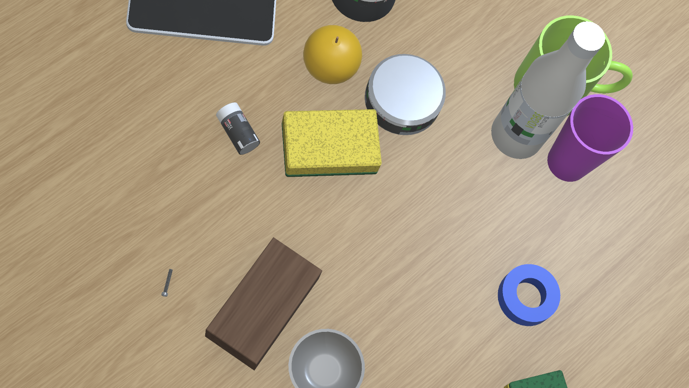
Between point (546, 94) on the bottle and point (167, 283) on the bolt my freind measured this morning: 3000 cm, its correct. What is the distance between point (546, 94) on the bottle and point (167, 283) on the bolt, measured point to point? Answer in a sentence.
It looks closer to 42.1 cm, so I'd double-check that 3000 cm.
